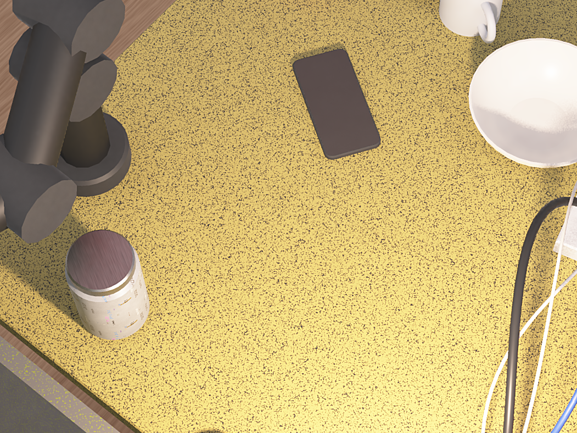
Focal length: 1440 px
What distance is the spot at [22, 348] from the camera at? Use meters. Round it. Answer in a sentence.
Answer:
The spot at [22, 348] is at a depth of 2.5 metres.
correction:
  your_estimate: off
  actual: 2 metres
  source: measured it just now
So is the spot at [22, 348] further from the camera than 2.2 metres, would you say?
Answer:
No.
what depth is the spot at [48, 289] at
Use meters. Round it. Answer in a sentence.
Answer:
In camera coordinates, the spot at [48, 289] has a depth of 1.3 metres.
